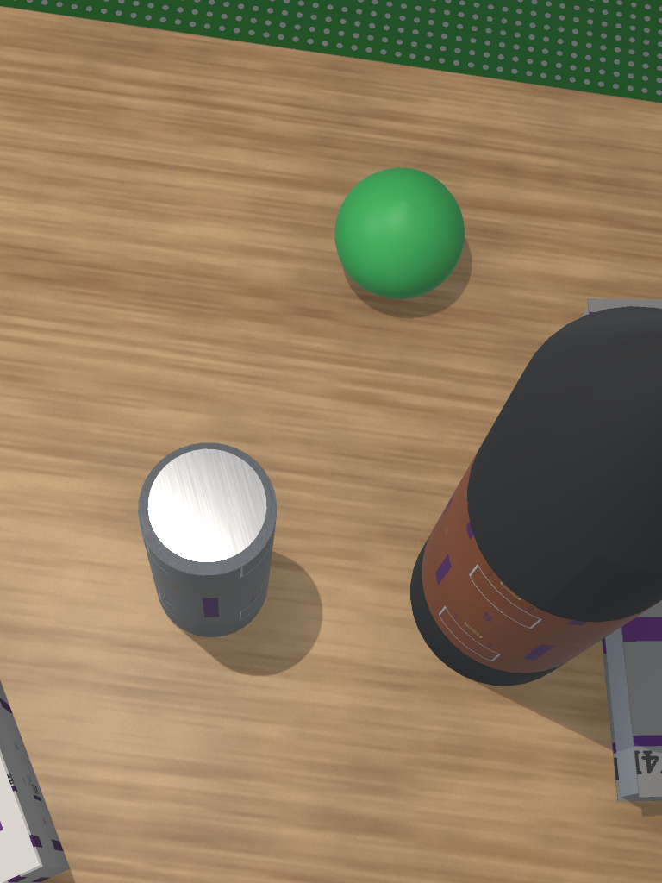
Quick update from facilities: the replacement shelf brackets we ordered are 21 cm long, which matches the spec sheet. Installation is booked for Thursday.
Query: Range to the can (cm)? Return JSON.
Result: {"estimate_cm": 46.6}
